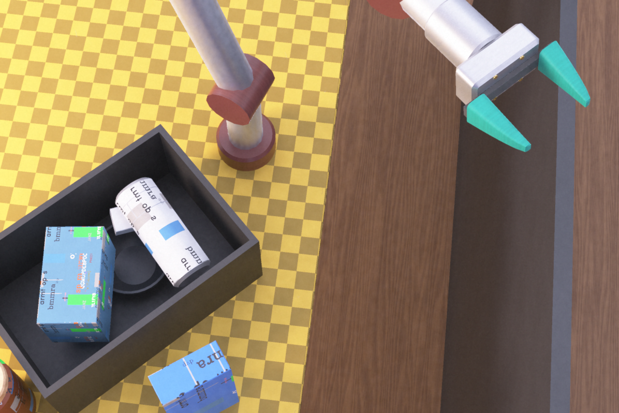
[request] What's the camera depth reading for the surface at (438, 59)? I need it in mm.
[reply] I'd say 2409 millimeters.
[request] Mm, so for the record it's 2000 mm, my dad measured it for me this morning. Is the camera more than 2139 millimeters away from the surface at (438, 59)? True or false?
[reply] False
